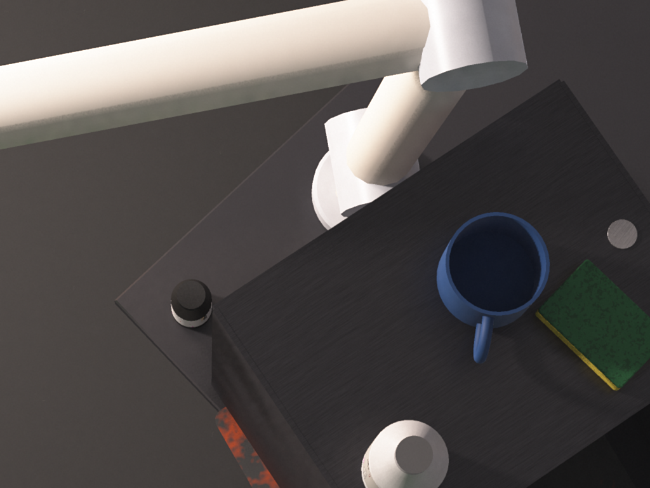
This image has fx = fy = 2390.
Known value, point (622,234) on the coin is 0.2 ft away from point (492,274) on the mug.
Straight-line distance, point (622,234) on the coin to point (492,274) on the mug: 0.2 ft.
